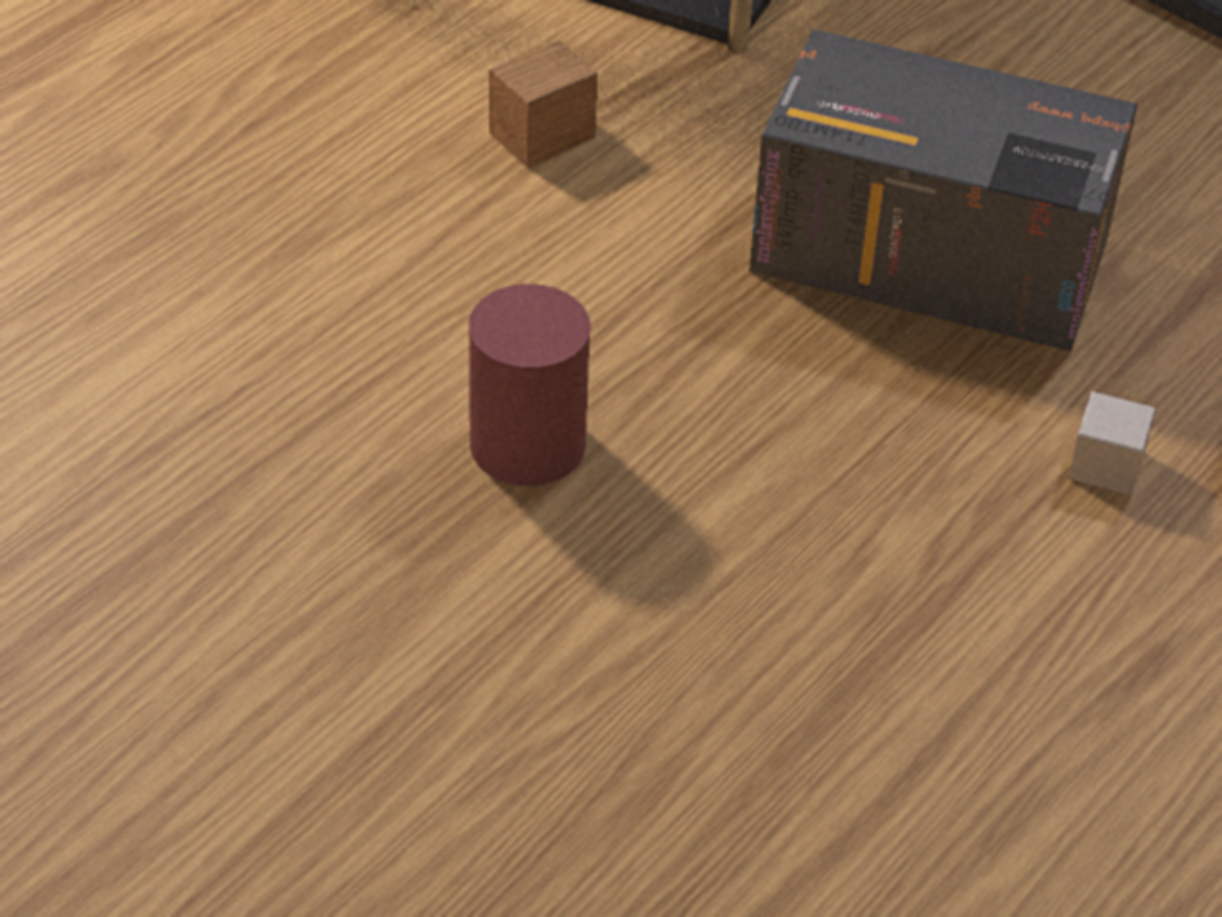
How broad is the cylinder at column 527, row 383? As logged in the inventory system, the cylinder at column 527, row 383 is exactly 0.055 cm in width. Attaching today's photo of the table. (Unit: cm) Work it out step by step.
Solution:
0.055 cm can't be right, so I'll go by the picture.
Depth: about 92.6 cm
Endpoints: (470, 384), (587, 384)
Apparent span = 587 - 470 = 117 px
Focal length: about 2650 px
Physical span = depth * apparent span / focal length = 92.6 * 117 / 2650 = 4.1 cm
